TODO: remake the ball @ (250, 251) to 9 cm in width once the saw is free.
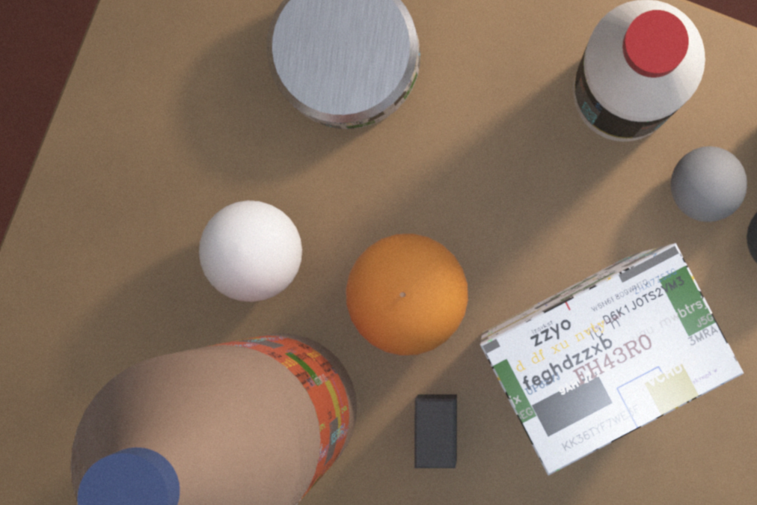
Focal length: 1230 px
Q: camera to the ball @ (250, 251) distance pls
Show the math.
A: Physical size ≈ 5.5 cm
Edges: (199, 251), (301, 251)
Size in the image = 301 − 199 = 102 px
Distance from the camera = focal length × physical size / size in the image = 1230 × 5.5 / 102 = 66.3 cm
